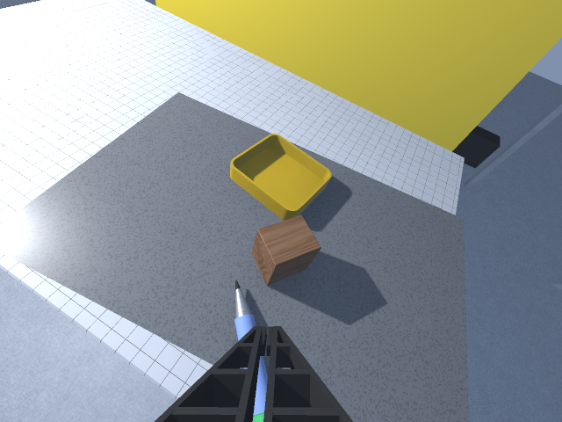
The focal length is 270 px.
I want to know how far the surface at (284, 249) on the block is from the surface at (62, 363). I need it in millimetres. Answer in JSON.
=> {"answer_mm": 1066}
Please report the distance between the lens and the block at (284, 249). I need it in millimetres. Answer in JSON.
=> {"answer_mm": 254}
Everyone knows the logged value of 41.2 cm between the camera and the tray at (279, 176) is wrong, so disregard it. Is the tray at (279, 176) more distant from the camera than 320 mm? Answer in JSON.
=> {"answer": true}
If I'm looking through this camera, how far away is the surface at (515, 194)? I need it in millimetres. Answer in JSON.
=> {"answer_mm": 1868}
